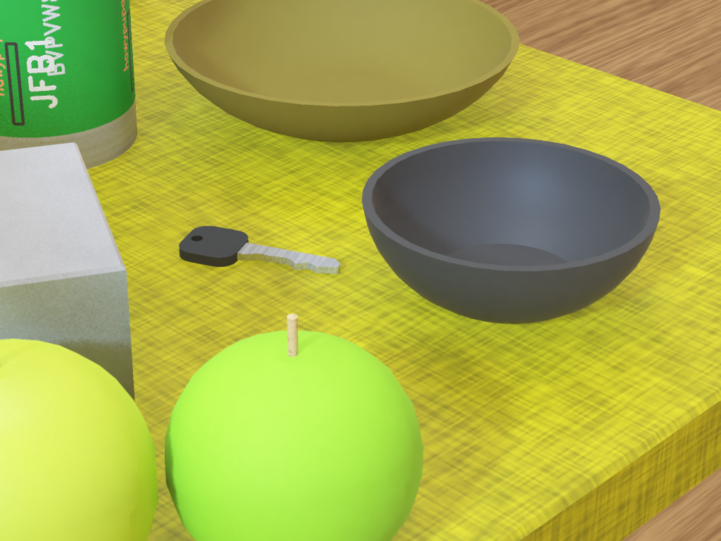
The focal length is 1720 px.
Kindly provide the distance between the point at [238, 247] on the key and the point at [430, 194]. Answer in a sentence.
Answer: I get 6.5 centimeters.
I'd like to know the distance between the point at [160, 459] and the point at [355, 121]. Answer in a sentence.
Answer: I get 18.2 centimeters.
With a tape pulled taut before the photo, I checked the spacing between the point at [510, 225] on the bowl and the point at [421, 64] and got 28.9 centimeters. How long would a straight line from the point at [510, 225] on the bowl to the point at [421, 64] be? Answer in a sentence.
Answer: That's given as 28.9 centimeters.
